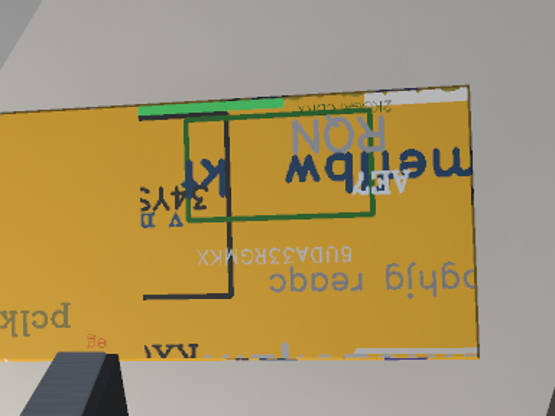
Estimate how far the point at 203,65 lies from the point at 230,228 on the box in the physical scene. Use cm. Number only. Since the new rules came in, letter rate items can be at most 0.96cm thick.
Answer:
9.3
